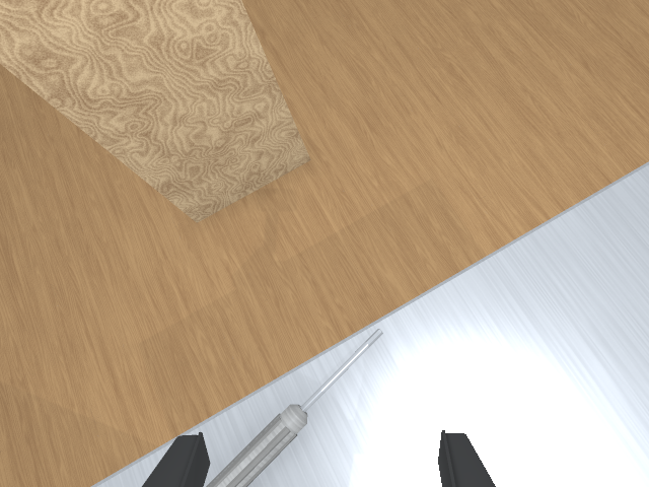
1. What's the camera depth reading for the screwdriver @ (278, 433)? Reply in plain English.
That's 227 millimetres.
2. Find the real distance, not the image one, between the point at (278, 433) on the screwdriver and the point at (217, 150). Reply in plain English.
969 millimetres or so.
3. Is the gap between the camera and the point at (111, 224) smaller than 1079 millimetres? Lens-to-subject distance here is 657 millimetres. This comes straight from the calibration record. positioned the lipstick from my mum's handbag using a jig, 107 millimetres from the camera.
Yes
